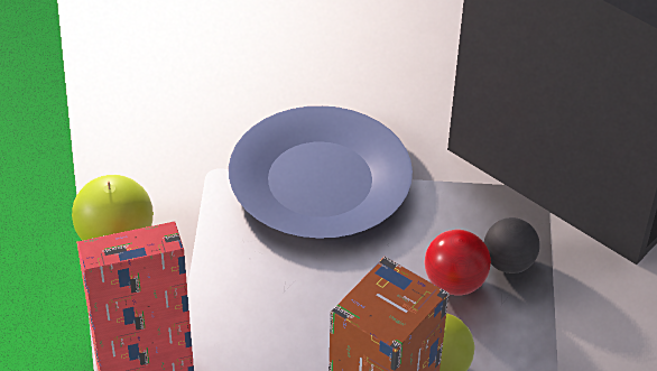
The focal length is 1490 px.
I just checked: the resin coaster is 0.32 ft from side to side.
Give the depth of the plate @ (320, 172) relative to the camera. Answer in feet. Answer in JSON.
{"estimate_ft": 5.3}
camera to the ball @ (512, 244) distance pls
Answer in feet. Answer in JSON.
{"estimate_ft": 4.9}
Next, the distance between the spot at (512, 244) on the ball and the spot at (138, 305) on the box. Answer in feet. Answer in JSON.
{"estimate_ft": 1.3}
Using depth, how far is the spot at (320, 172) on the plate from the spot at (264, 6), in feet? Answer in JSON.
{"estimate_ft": 1}
